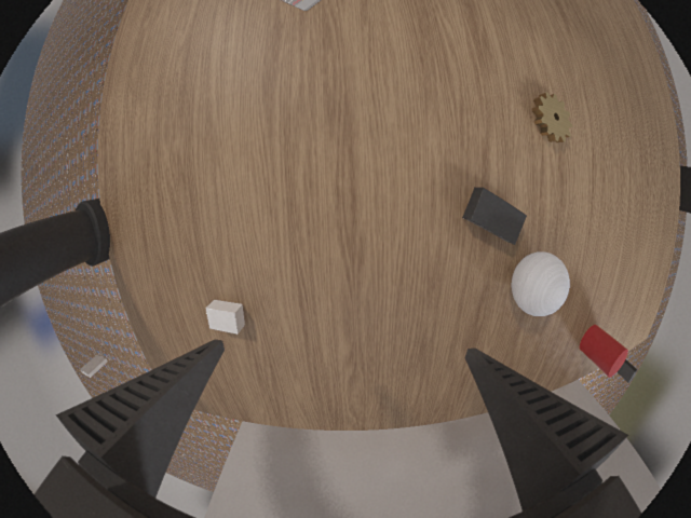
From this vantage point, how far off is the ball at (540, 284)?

Approximately 0.155 m.

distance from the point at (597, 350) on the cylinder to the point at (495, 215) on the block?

Approximately 0.291 m.

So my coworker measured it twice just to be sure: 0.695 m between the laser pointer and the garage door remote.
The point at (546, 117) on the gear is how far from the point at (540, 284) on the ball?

Approximately 0.16 m.

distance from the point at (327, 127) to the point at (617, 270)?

Approximately 0.44 m.

